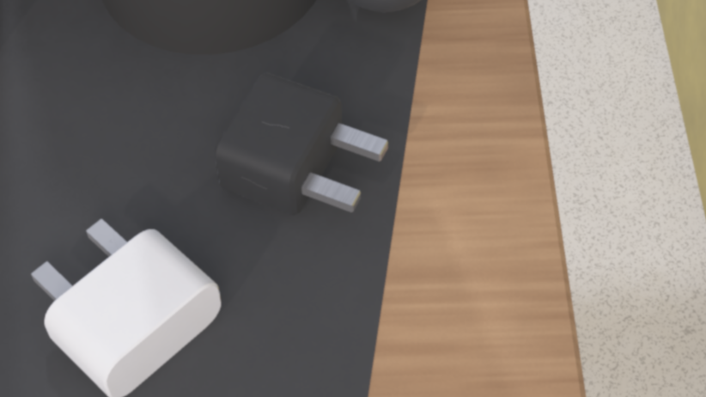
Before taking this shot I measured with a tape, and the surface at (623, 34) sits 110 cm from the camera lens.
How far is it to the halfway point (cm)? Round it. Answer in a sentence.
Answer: That would be 55 cm.
